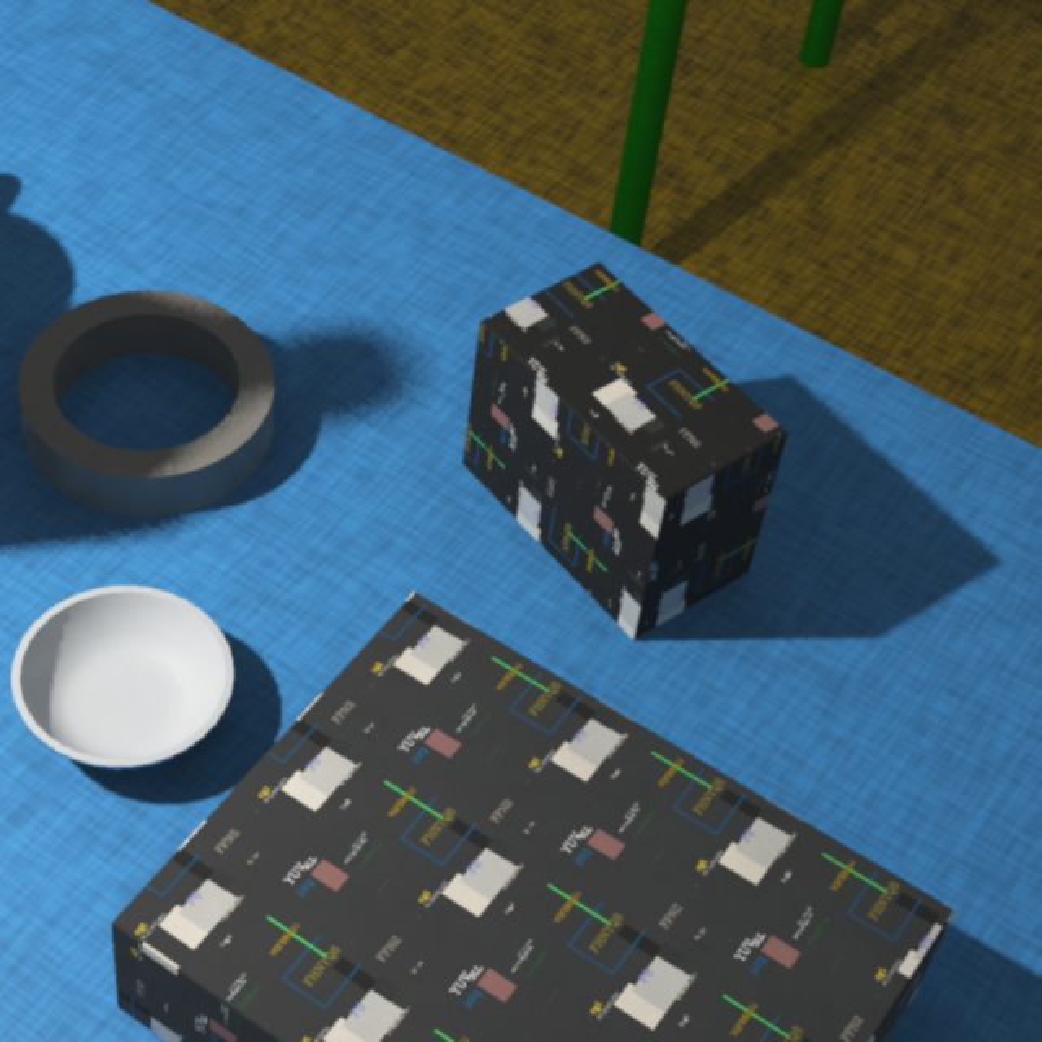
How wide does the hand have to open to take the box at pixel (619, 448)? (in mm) 101 mm
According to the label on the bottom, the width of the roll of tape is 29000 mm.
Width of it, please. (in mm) That 29000 mm doesn't fit this picture. I'd estimate 101 mm.
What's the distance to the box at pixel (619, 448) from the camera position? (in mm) 817 mm
